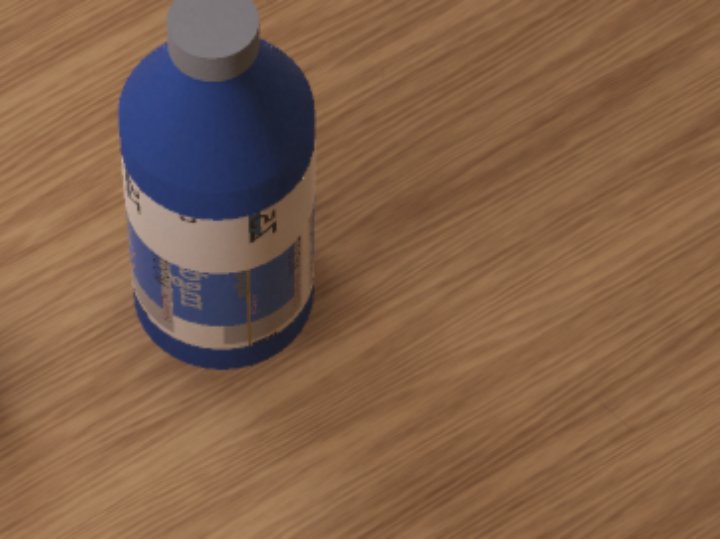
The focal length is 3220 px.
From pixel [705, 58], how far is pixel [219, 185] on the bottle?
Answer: Around 25.7 cm.
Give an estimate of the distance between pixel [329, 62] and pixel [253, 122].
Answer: Around 18.4 cm.
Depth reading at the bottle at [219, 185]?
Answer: Around 106.5 cm.
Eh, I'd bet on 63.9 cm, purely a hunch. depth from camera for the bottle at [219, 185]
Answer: Around 106.5 cm.
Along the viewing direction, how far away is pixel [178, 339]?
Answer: Around 115.4 cm.
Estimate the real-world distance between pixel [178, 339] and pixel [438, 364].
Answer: Around 9.5 cm.
